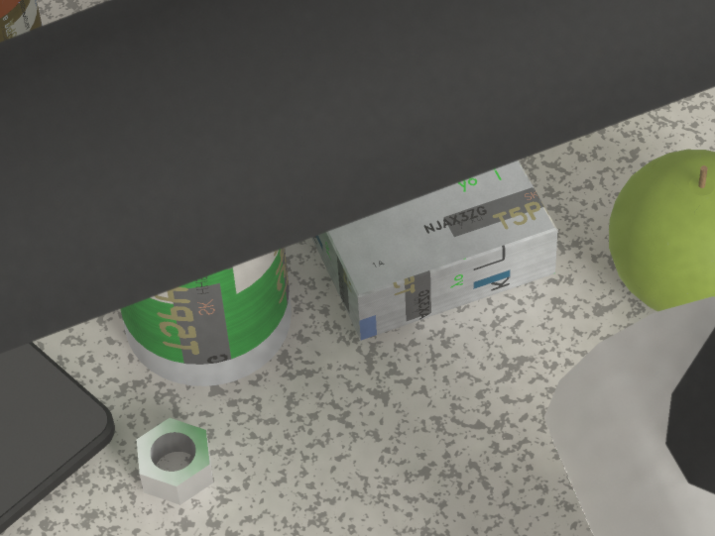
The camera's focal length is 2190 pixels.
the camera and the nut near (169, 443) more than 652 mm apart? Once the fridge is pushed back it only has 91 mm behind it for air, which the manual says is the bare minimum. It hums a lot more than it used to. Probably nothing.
Yes.
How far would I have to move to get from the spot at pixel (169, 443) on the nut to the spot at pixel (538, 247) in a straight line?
About 159 mm.
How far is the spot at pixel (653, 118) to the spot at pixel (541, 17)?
About 484 mm.
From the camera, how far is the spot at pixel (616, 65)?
About 432 mm.
